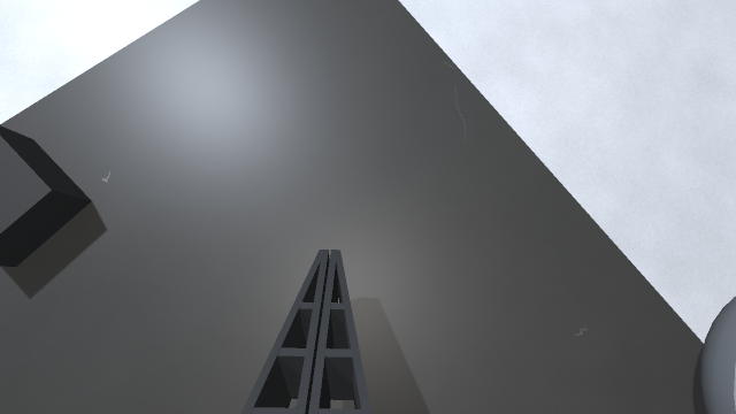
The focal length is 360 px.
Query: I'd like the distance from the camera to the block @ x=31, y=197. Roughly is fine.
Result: 10 centimetres.
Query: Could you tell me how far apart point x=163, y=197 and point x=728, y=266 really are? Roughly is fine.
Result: 19 centimetres.
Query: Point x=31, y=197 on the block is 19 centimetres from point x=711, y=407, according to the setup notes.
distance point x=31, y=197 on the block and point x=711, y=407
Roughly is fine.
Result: 19 centimetres.
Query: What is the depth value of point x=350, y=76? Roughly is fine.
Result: 13 centimetres.
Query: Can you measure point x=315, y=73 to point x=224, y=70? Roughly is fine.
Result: 3 centimetres.
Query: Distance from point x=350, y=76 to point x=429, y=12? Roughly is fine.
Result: 4 centimetres.
